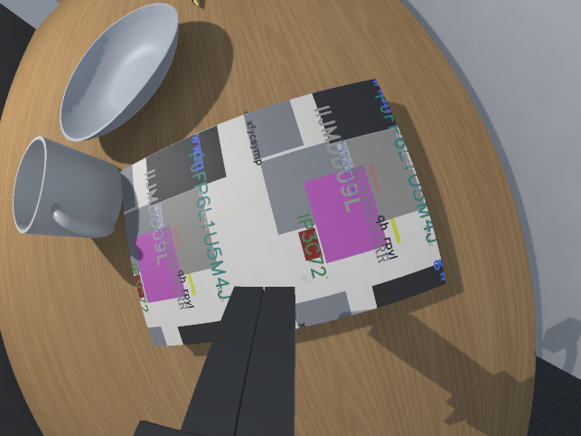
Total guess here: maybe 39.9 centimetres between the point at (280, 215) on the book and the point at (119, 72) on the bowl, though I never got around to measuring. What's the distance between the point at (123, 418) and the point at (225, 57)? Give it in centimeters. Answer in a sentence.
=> The distance from the point at (123, 418) to the point at (225, 57) is 43.5 centimetres.
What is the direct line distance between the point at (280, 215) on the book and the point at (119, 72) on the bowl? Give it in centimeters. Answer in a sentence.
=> Measured point to point, the point at (280, 215) on the book and the point at (119, 72) on the bowl are 29.1 centimetres apart.
